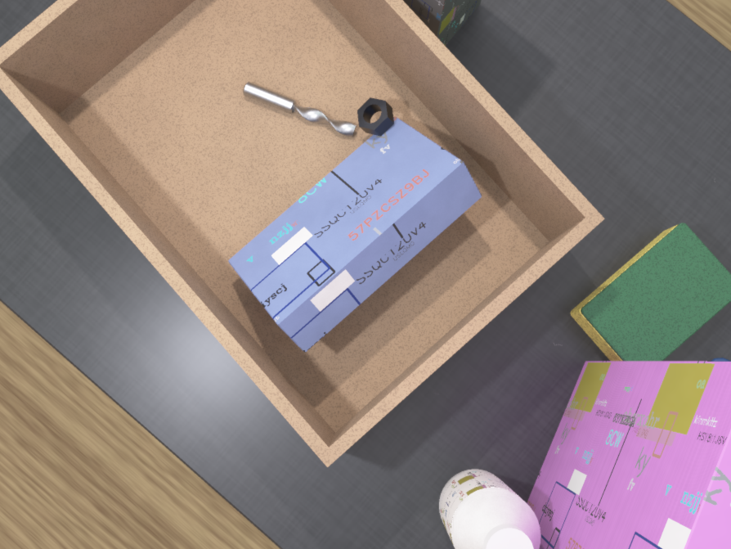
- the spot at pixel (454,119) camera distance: 666 mm
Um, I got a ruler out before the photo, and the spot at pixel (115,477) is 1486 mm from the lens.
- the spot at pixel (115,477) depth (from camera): 1486 mm
